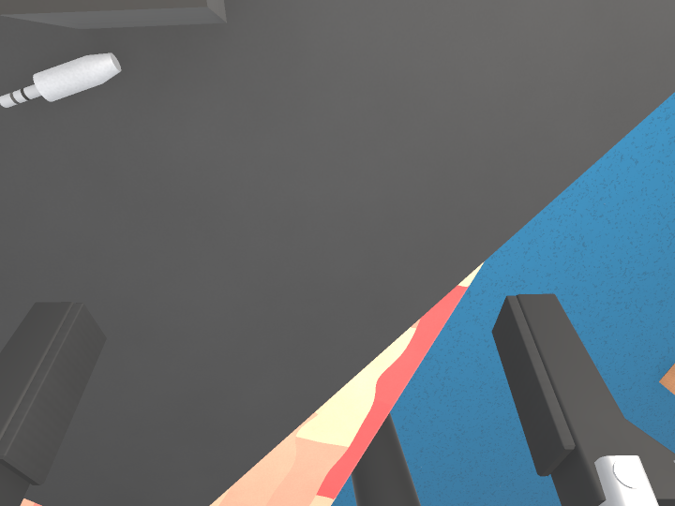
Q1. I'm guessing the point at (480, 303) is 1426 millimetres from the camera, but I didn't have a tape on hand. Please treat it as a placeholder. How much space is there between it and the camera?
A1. 1156 millimetres

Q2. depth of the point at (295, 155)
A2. 159 millimetres

